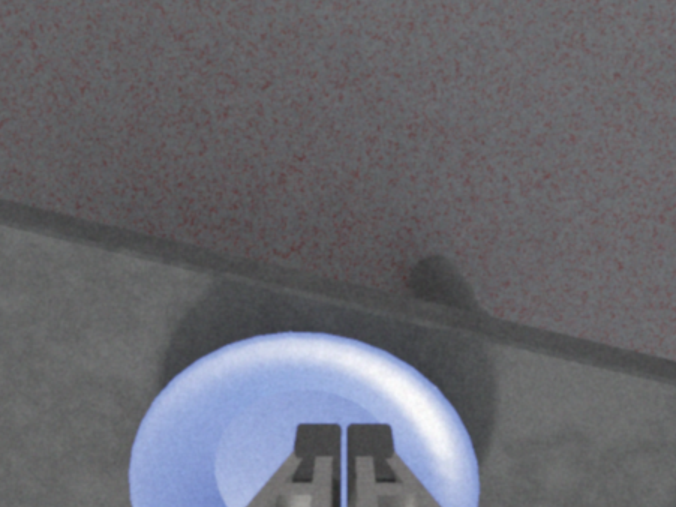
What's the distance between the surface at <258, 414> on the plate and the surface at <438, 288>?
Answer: 54.7cm
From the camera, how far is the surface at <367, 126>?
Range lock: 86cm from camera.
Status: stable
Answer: 86cm
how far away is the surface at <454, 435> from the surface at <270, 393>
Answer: 7.8cm
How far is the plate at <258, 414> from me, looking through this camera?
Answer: 24.5cm
